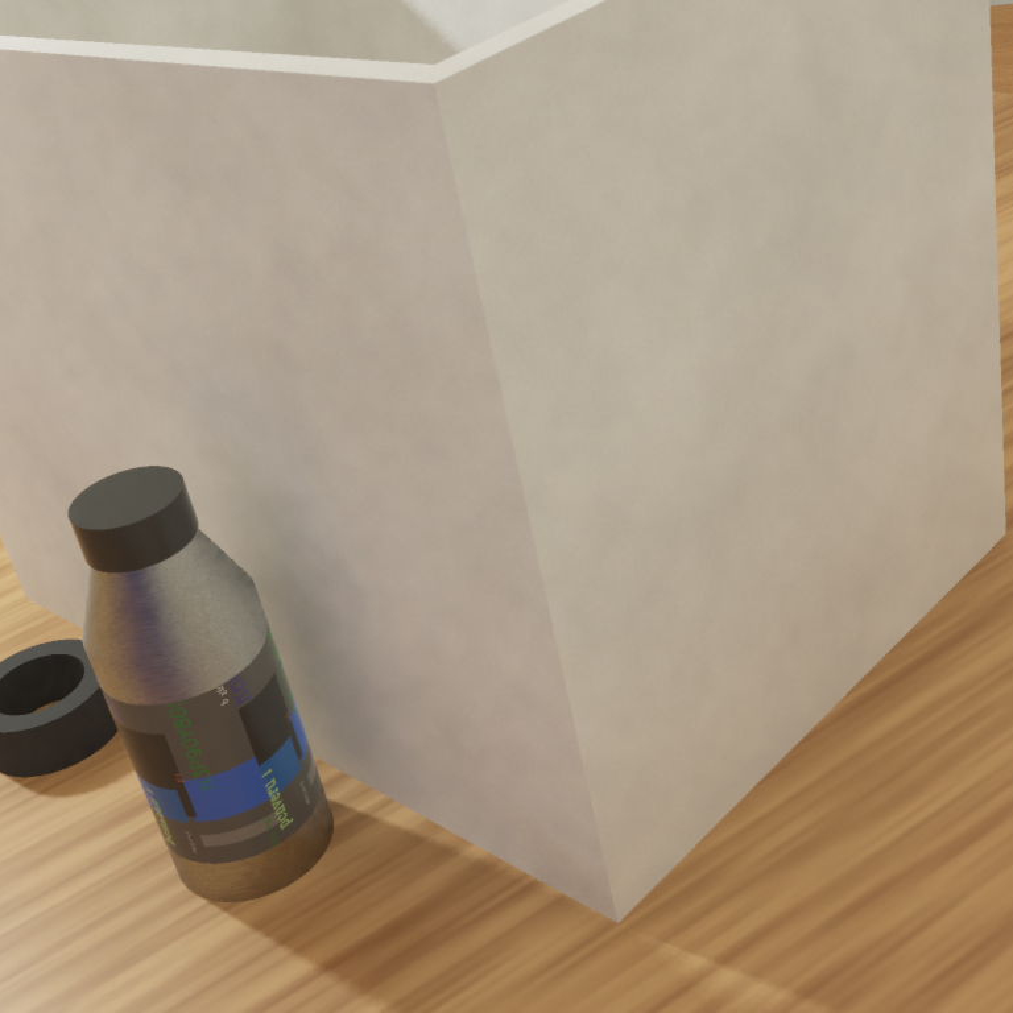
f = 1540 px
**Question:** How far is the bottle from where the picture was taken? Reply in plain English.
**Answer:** The bottle sits about 39 centimeters away.

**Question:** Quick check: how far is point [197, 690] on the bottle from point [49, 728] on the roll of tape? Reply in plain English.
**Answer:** Around 12 centimeters, point to point.

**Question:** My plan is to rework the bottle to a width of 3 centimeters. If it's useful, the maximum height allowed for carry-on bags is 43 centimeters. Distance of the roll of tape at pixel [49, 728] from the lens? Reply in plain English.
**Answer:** 49 centimeters, roughly.

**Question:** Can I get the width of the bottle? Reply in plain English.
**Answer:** Close to 5 centimeters.

